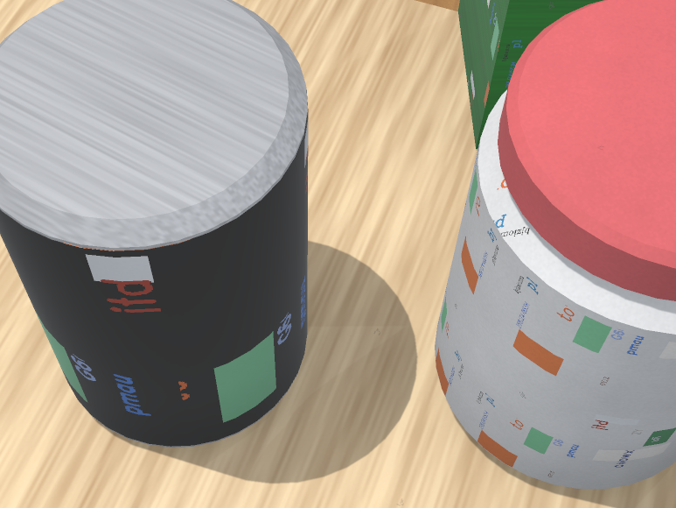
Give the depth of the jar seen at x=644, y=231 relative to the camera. Approx. 0.192m.
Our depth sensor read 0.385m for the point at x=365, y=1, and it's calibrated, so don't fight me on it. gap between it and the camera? 0.385m.
